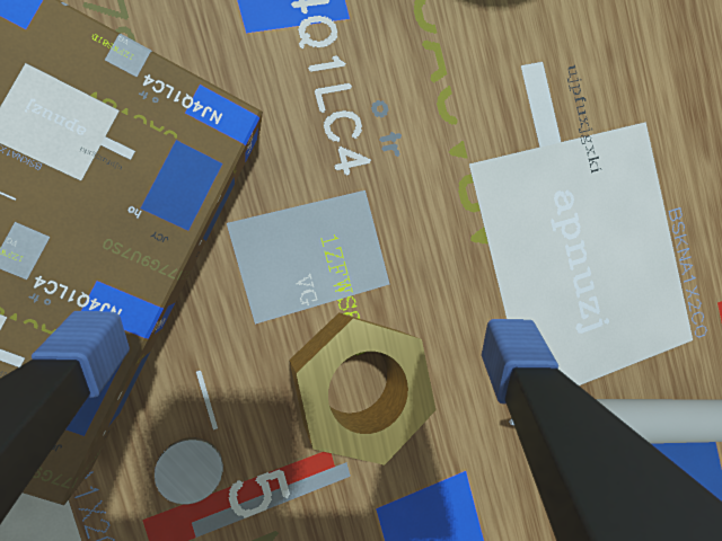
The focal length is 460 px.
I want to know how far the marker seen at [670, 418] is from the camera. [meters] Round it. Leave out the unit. 0.17
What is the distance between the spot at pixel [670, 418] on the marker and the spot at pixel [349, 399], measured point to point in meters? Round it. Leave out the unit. 0.12
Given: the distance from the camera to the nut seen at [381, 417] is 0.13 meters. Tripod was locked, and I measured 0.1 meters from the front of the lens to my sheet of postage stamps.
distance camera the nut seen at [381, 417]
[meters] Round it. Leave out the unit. 0.13
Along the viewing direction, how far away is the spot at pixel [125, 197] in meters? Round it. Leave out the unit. 0.1
